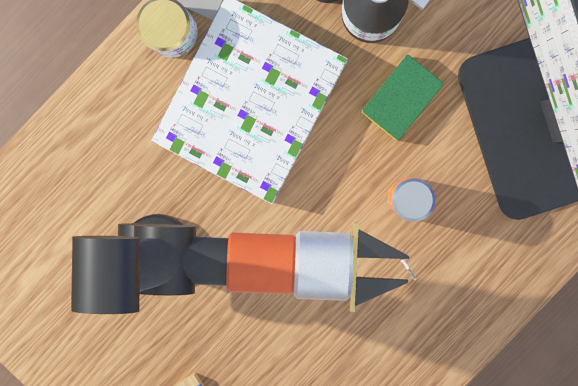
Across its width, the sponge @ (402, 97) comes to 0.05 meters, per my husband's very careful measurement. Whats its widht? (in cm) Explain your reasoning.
True size ≈ 5.0 cm (from the question)
There's nothing to calculate: the width is 5.0 cm.
